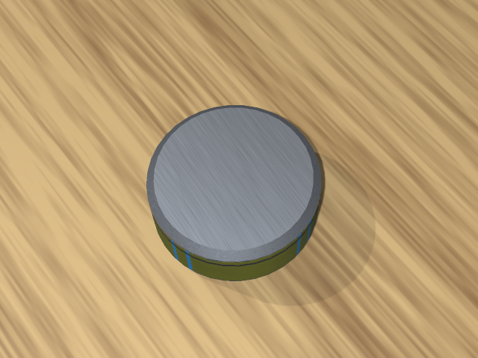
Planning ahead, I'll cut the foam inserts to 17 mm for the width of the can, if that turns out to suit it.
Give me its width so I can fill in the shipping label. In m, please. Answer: 0.083 m
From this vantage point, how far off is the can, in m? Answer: 0.39 m
